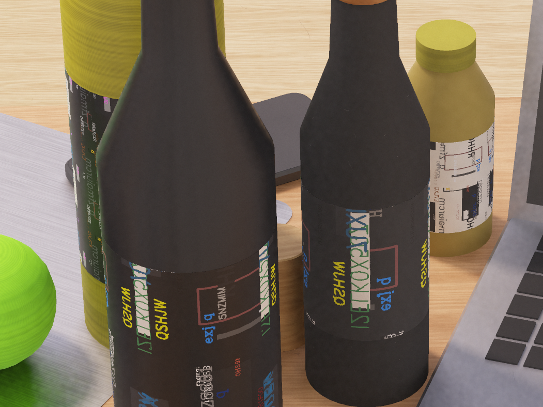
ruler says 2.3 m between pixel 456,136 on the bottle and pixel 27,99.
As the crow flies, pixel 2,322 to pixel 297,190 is 0.29 m.
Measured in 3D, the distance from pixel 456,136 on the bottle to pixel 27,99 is 2.3 m.
